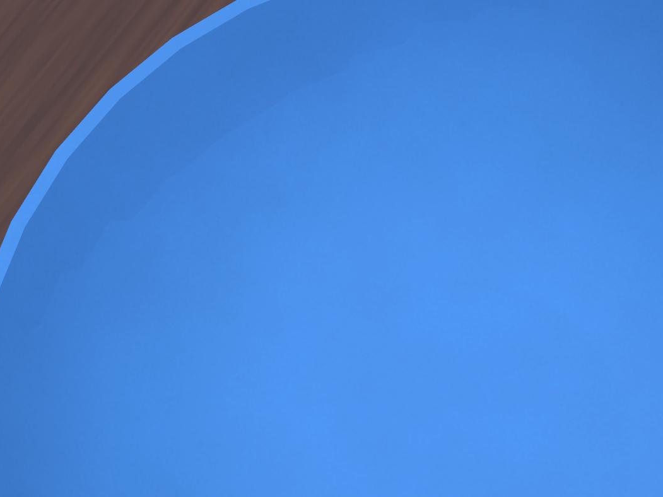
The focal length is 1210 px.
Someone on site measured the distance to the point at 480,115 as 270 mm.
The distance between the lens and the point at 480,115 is 270 mm.
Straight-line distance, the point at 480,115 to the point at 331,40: 39 mm.
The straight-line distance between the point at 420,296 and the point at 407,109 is 43 mm.
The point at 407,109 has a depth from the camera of 270 mm.
